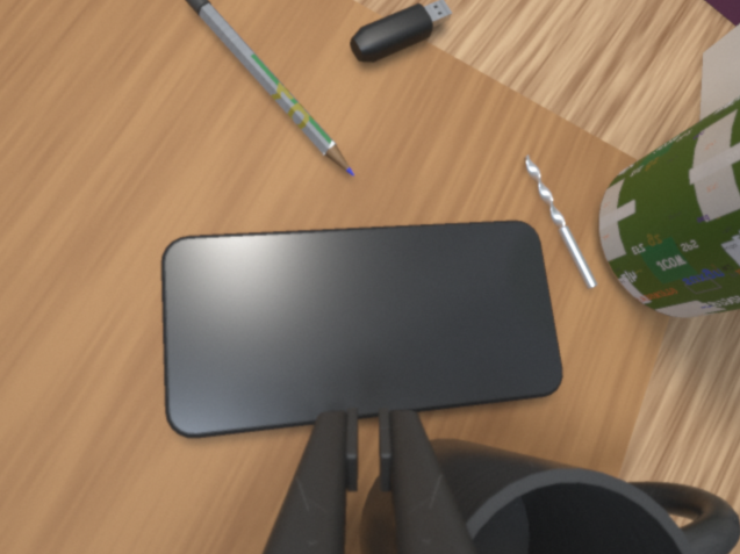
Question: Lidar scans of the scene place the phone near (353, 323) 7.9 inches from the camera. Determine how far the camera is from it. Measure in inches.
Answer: You said it's 7.9 inches.

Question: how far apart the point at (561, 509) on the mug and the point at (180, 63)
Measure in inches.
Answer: I get 8.7 inches.

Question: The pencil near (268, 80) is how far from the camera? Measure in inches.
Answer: 8.5 inches.

